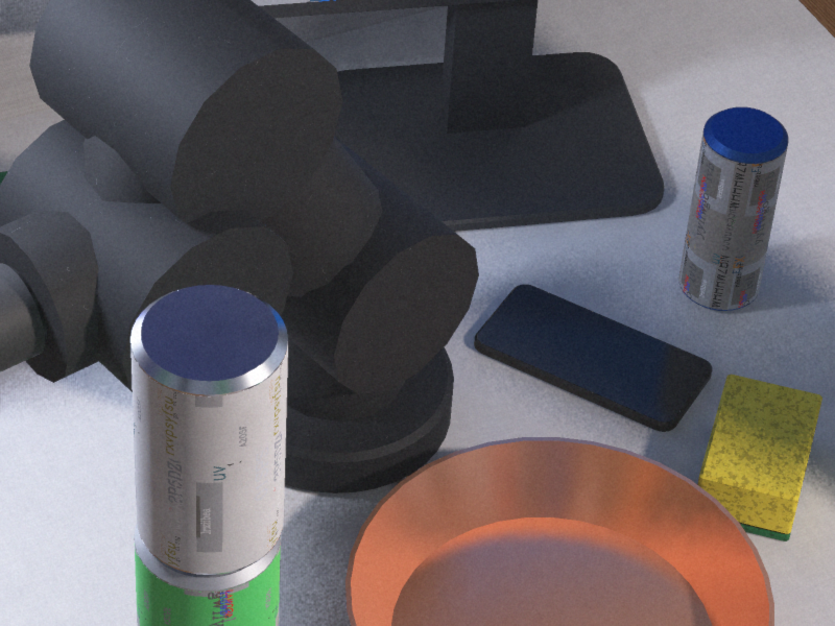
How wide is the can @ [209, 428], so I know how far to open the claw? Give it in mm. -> 65 millimetres
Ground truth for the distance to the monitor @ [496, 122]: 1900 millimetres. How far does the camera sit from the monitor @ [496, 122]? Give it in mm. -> 1900 millimetres
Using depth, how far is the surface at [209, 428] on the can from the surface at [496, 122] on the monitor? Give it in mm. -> 785 millimetres
